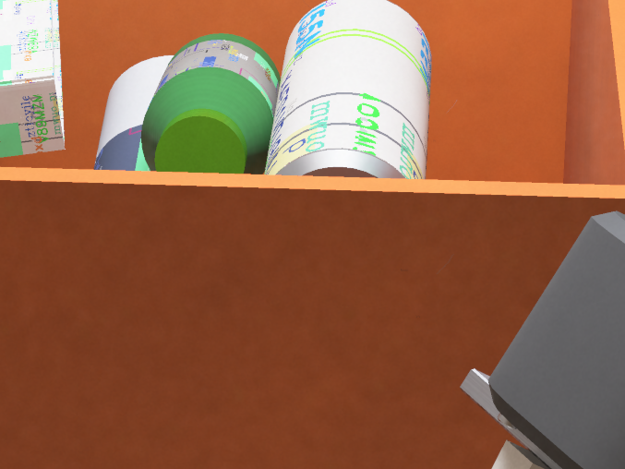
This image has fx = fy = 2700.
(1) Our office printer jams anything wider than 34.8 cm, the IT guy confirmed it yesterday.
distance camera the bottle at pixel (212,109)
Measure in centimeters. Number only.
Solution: 90.4
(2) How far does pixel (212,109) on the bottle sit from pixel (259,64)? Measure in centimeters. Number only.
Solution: 7.3
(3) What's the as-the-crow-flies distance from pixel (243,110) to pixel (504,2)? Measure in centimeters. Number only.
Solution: 21.5
